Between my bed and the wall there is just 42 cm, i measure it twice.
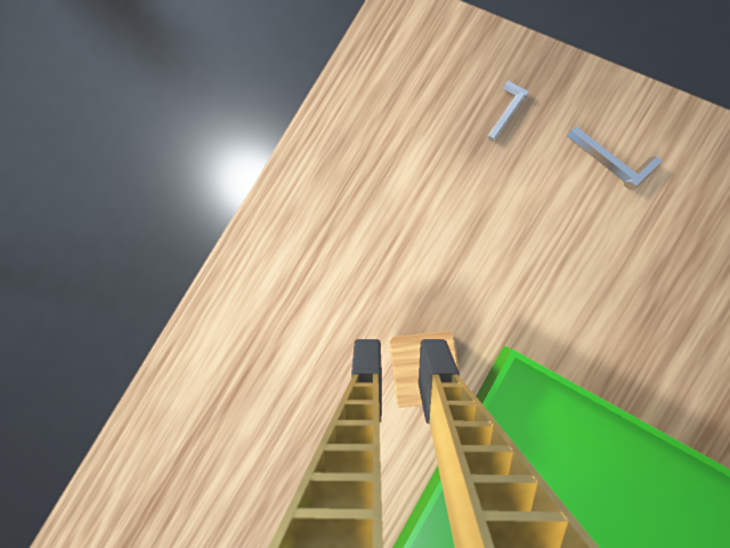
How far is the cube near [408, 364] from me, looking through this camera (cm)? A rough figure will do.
about 20 cm
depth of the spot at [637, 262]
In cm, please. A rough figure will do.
about 23 cm
